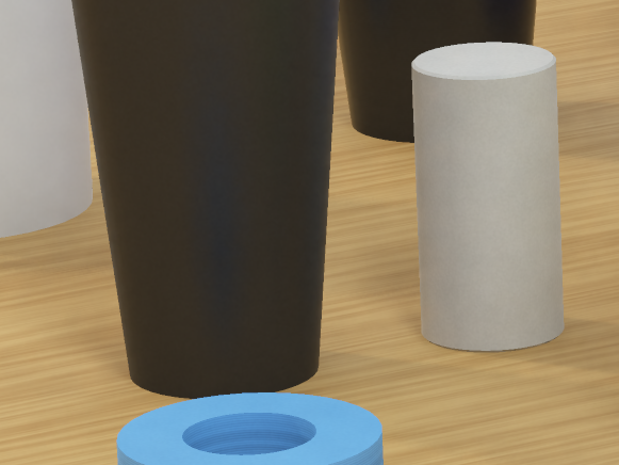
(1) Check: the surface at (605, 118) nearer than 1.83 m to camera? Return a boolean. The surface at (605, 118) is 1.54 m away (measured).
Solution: true
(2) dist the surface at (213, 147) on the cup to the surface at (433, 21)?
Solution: 0.25 m
